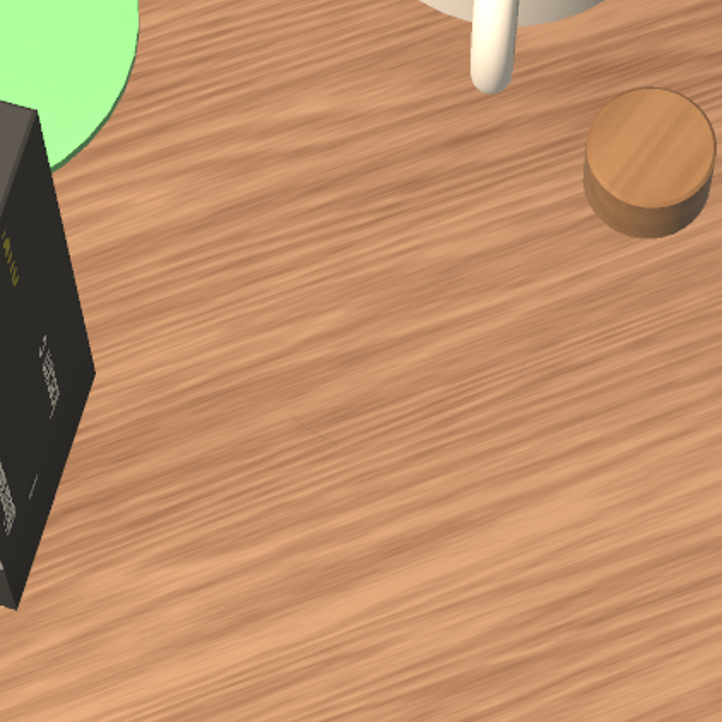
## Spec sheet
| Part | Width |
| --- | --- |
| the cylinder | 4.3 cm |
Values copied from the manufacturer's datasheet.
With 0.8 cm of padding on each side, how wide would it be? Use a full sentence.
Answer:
That would be 5.9 cm.
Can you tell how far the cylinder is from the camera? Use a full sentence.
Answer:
Measured from the camera, the cylinder is 139.5 cm away.
